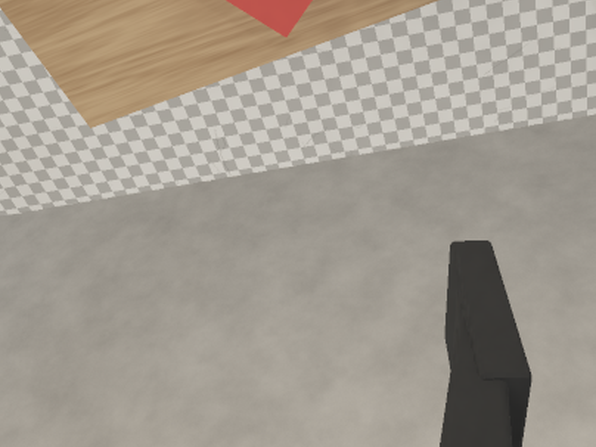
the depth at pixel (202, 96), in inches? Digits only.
19.3
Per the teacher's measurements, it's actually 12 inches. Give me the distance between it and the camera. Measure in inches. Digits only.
12
